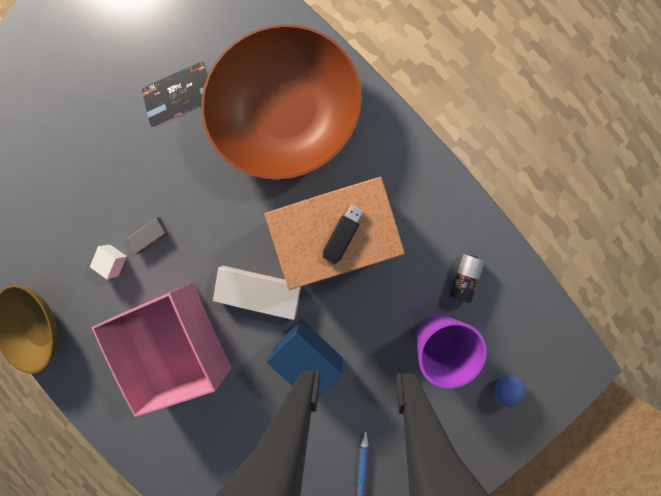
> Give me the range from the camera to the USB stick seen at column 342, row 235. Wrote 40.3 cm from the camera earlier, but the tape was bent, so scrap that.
38 cm, roughly.
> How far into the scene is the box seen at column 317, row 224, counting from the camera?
About 38.9 cm.
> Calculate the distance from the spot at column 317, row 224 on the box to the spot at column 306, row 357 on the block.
I get 13.9 cm.
